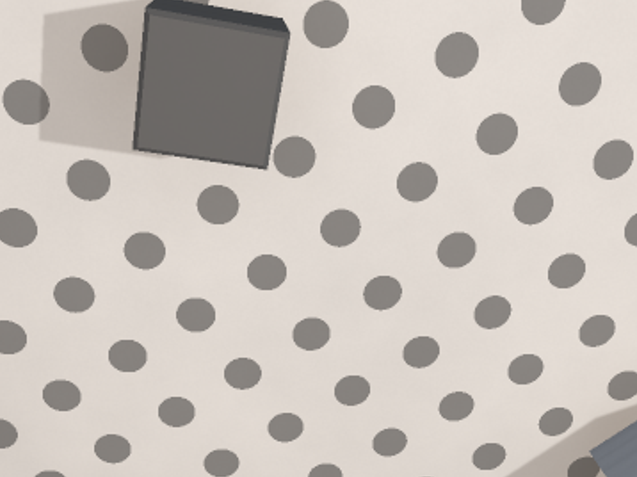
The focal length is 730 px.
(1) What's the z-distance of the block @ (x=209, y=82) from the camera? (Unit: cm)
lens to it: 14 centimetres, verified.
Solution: 14
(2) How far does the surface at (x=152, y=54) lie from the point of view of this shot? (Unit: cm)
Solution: 13.7
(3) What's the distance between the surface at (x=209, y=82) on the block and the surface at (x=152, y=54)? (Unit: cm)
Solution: 1.2
